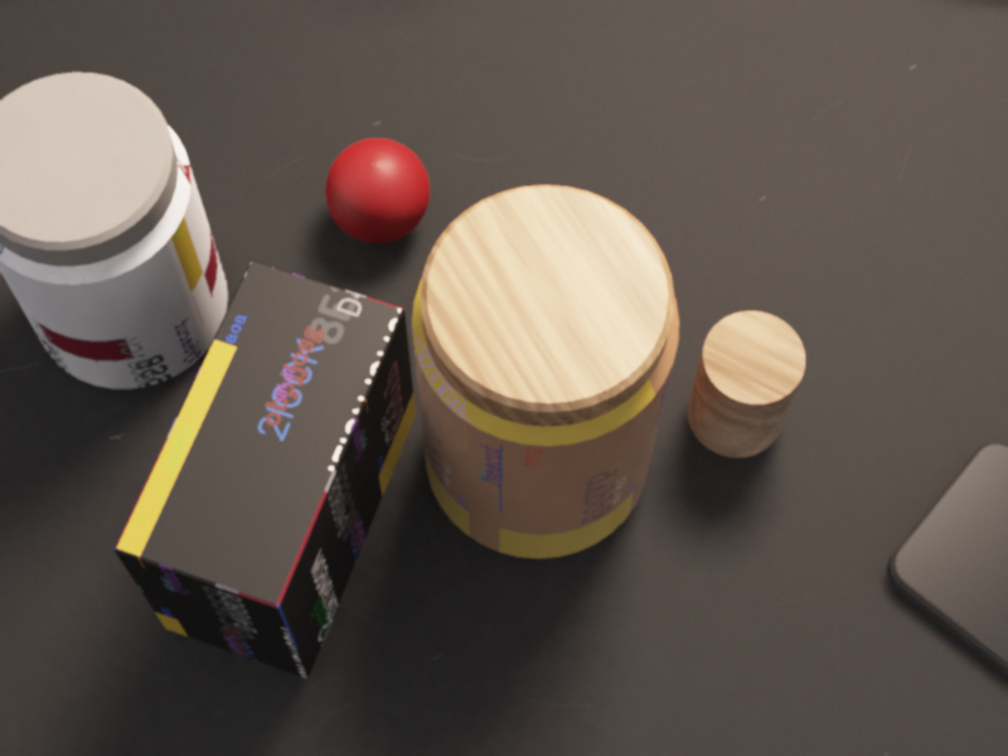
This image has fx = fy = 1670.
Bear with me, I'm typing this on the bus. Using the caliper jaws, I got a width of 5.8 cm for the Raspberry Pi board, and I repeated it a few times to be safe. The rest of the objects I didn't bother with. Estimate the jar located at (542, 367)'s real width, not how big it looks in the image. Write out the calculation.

Distance: about 50.8 cm
Endpoints: (414, 341), (663, 400)
Span in pixels = sqrt((663 - 414)^2 + (400 - 341)^2) = 256 px
Actual span = distance * span in pixels / focal length = 50.8 * 256 / 1670 = 7.8 cm
